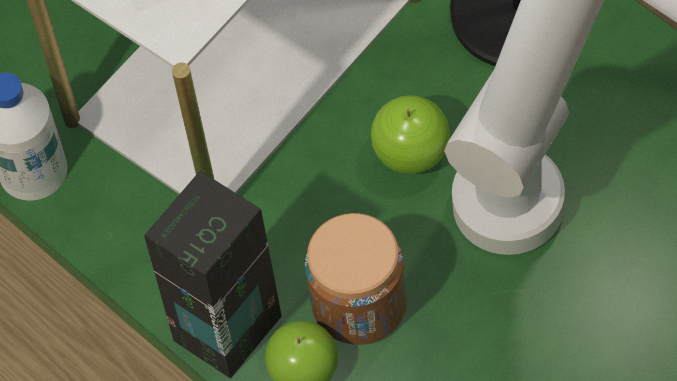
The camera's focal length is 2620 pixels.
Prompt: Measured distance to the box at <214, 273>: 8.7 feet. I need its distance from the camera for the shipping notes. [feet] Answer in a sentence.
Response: It's 8.7 feet away.

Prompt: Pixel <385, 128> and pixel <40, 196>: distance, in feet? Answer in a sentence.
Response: I get 1.3 feet.

